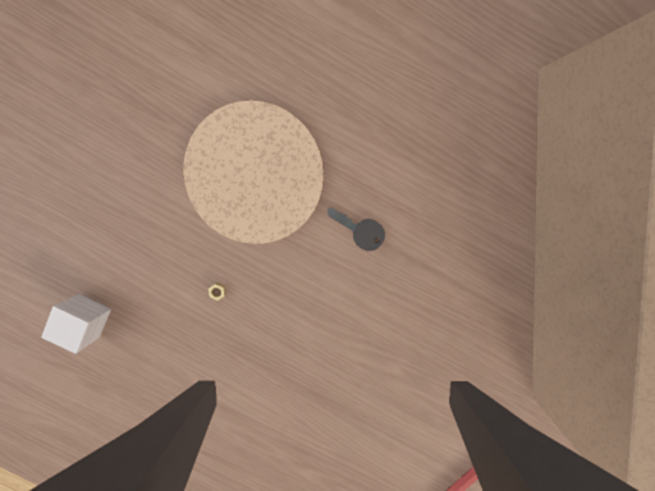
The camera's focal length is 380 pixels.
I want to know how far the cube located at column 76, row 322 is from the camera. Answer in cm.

Roughly 23.1 cm.

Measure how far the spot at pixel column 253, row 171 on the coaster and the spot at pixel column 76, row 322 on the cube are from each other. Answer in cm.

Estimated: 14.4 cm.

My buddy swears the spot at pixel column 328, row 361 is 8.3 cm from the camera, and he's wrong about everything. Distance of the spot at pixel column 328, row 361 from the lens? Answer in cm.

About 25.5 cm from the camera.

